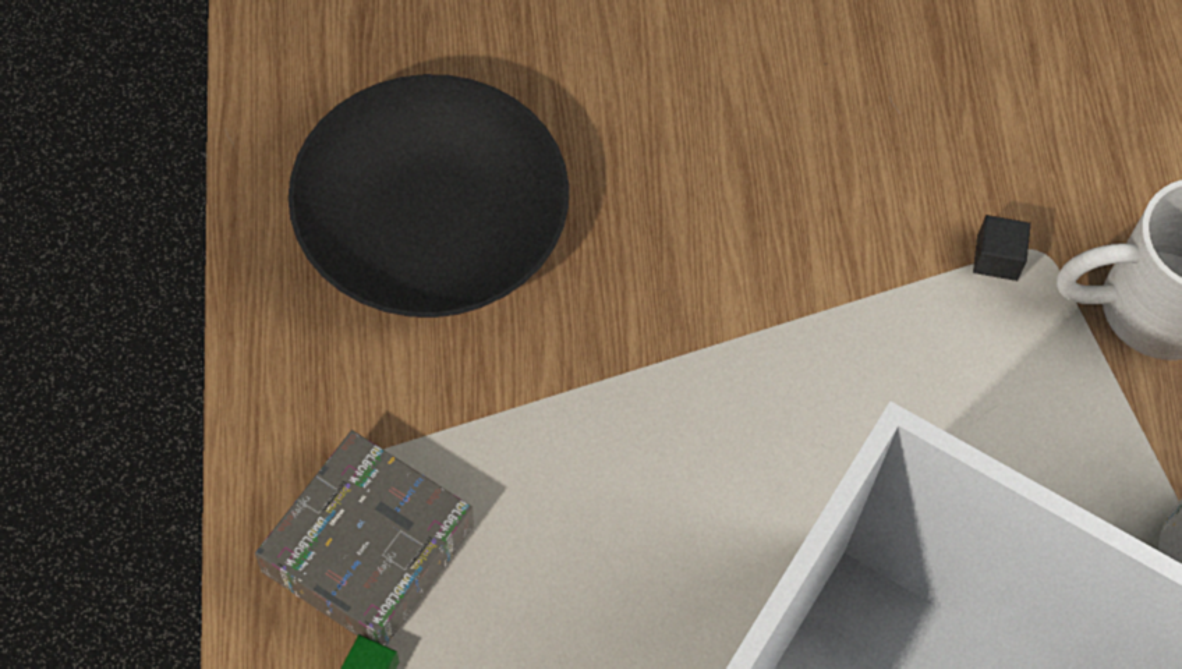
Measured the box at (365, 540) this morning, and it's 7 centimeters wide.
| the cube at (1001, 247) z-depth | 95 centimeters |
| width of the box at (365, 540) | 7 centimeters |
